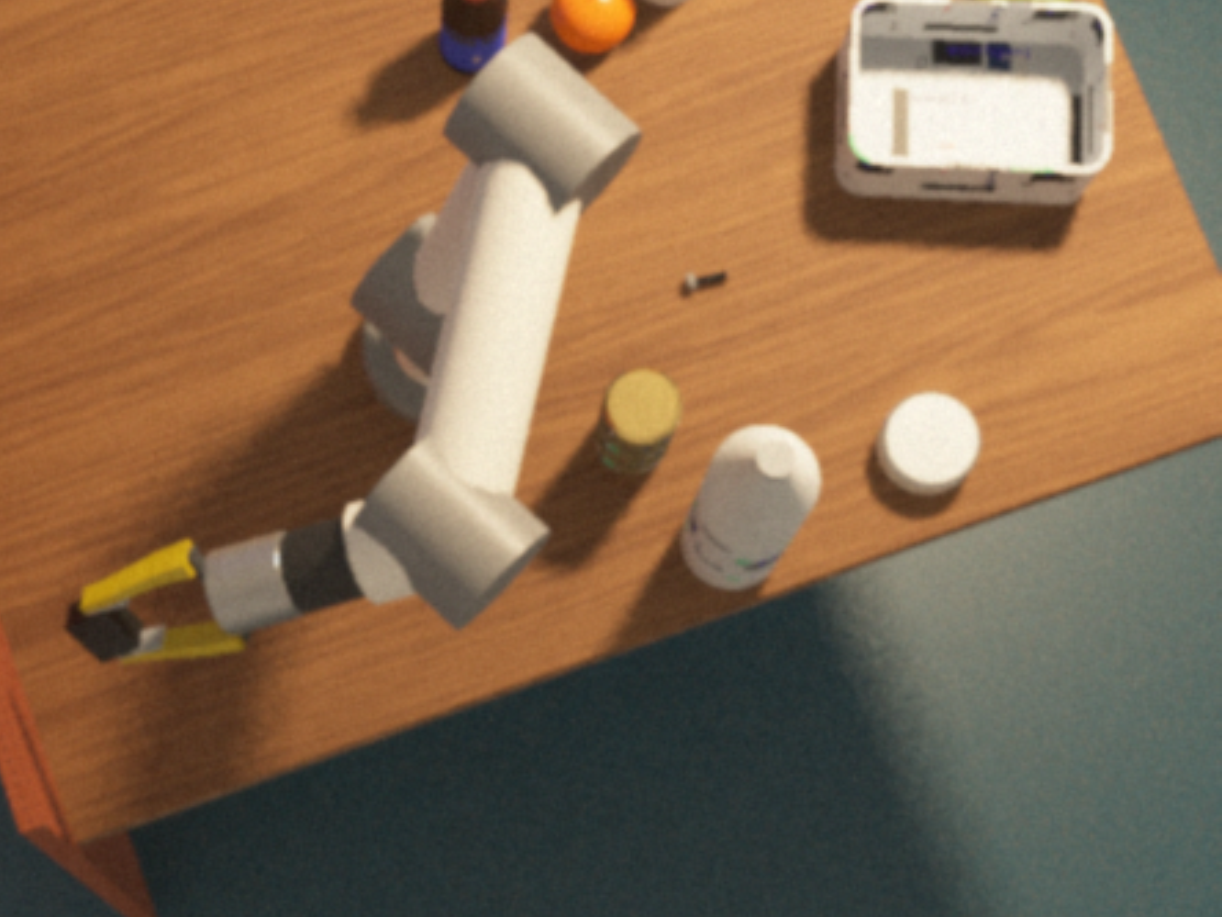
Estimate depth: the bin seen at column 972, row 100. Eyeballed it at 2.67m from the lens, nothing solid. Approximately 2.6m.
